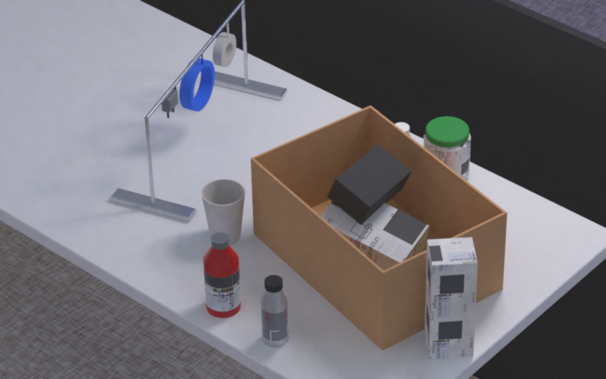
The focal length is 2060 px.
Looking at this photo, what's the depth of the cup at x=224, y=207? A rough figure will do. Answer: 3.6 metres
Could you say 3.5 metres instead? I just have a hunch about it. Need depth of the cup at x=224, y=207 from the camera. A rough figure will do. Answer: 3.6 metres
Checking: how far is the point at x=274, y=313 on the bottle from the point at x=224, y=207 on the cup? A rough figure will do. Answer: 0.3 metres
